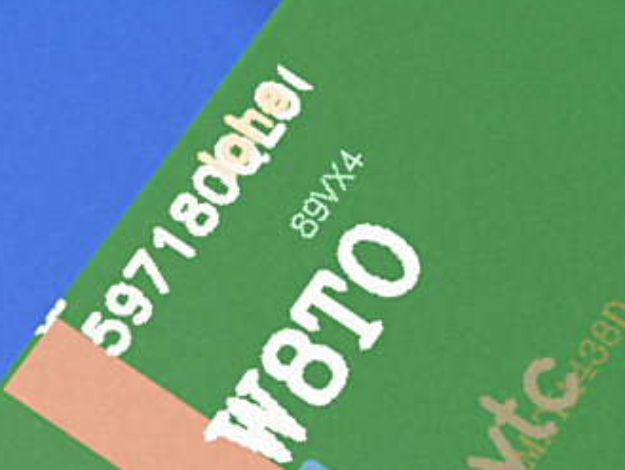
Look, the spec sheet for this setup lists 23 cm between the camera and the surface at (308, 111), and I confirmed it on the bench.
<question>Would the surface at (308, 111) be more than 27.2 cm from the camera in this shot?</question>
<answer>no</answer>
